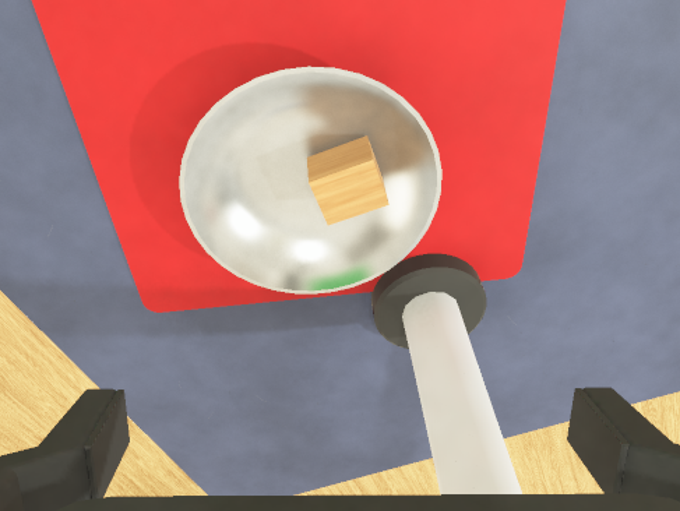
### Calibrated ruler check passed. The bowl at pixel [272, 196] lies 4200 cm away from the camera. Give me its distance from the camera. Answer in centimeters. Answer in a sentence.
That 4200 cm doesn't fit this picture. I'd estimate 43.1 cm.

